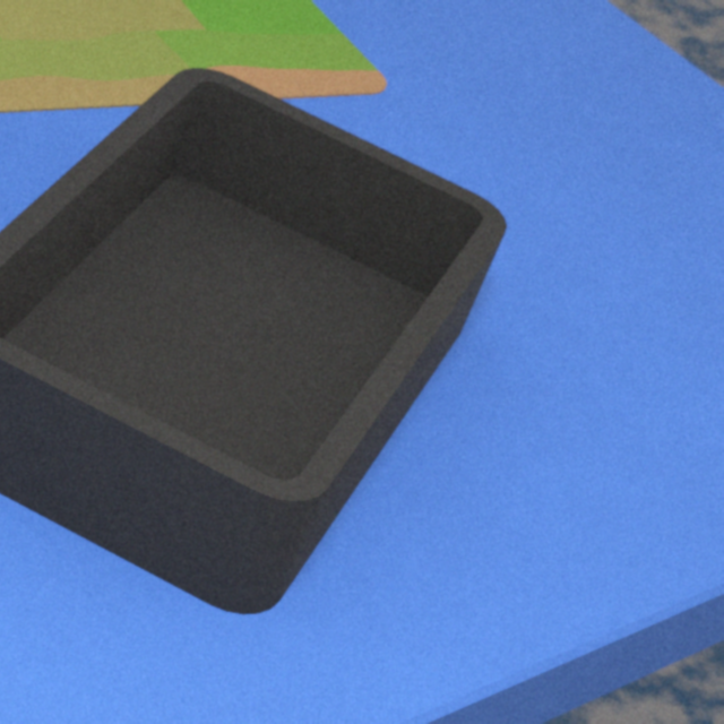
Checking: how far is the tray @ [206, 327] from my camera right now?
686 millimeters, roughly.
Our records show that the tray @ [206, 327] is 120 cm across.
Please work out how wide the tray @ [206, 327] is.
I think there's been a mix-up: it looks like 120 millimeters, not 120 cm.
